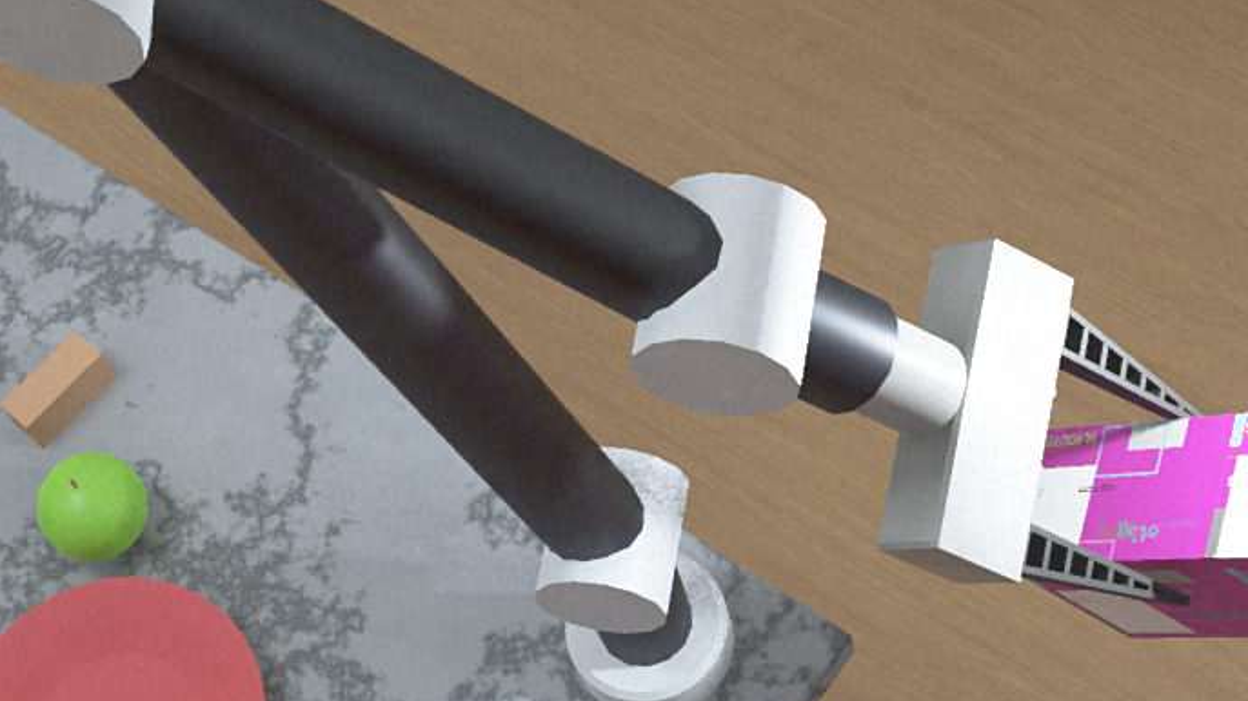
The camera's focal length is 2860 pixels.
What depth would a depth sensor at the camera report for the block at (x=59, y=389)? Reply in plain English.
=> Roughly 1.68 m.
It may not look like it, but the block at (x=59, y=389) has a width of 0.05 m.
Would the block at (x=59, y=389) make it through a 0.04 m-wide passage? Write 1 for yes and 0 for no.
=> 0
